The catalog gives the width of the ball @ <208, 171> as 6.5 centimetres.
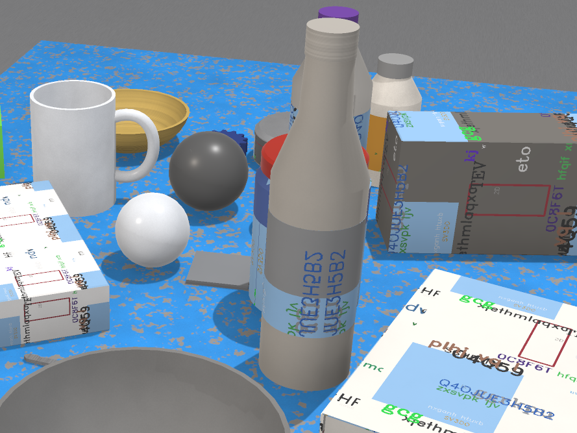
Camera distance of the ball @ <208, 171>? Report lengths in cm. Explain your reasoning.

True size = 6.5 cm, as given
Endpoints: (169, 171), (248, 171)
Size in the image = 248 − 169 = 79 px
Focal length ≈ 1120 px
Depth = focal length × true size ÷ size in the image = 1120 × 6.5 ÷ 79 = 92.2 cm
